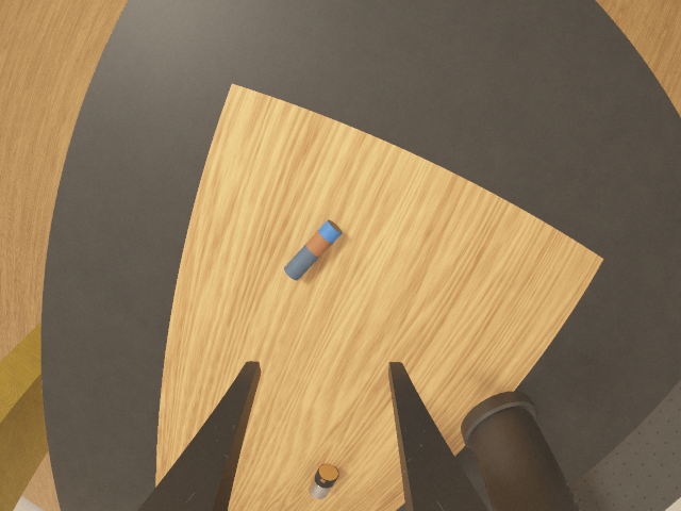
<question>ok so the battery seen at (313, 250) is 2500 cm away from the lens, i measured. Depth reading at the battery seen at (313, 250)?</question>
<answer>Roughly 24.8 cm. The 2500 cm figure must have the wrong number or unit.</answer>
